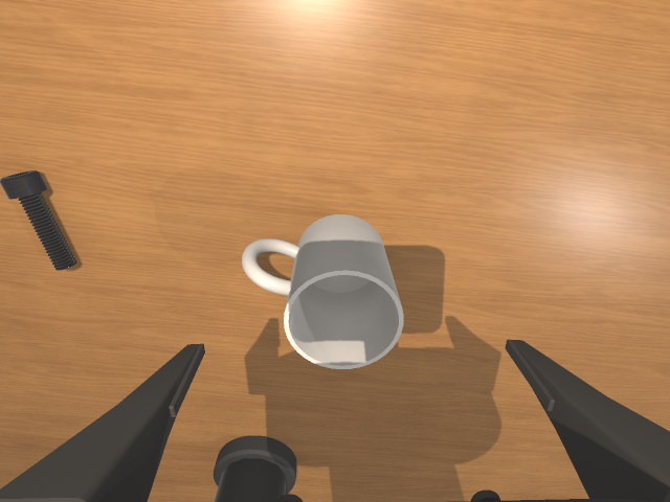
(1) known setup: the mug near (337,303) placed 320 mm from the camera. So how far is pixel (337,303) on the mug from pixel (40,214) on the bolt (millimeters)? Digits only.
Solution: 237
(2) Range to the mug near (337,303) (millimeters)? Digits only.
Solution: 320
